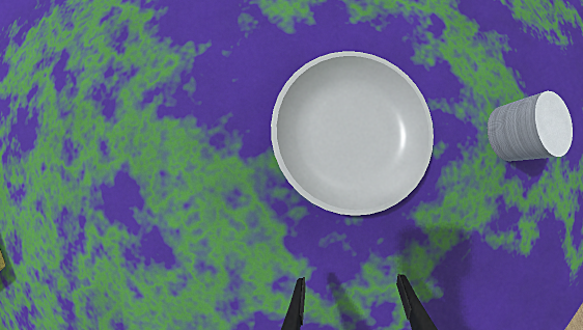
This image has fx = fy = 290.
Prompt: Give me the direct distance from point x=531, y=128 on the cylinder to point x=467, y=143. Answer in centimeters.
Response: about 4.9 cm

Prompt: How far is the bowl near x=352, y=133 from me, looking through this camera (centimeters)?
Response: about 16.5 cm

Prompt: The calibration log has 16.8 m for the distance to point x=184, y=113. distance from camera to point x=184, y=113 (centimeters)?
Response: That 16.8 m doesn't fit this picture. I'd estimate 16.8 cm.

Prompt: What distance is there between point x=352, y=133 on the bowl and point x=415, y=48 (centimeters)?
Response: about 7.8 cm

